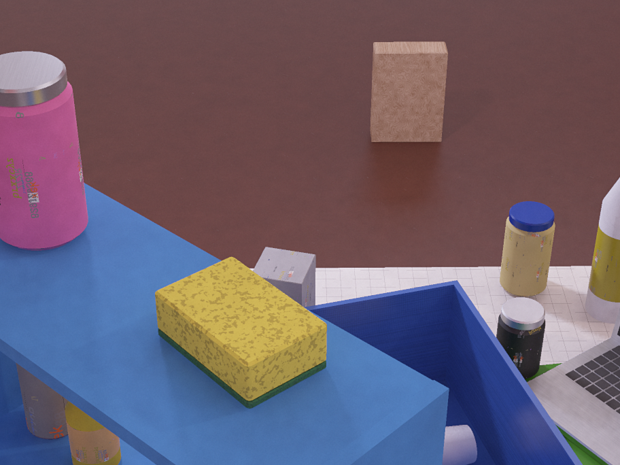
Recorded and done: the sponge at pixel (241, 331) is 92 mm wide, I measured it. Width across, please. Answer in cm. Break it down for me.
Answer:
Real size = 9.2 cm (given)
No estimate is needed, so the answer is 9.2 cm.
